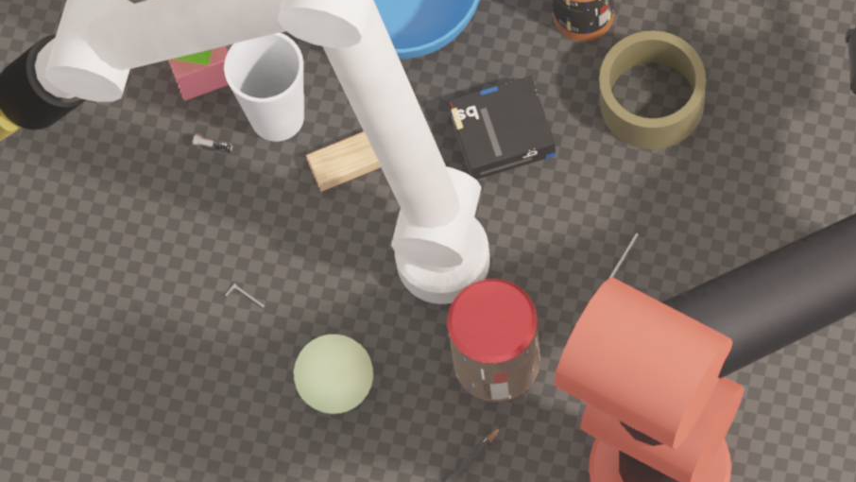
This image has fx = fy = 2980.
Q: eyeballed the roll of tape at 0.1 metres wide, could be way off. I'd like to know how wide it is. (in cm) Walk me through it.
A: Depth ≈ 260.4 cm
Edge pixels: (600, 90), (704, 90)
Size in the image = 704 − 600 = 104 px
True size = depth × size in the image / focal length = 260.4 × 104 / 2980 = 9.1 cm
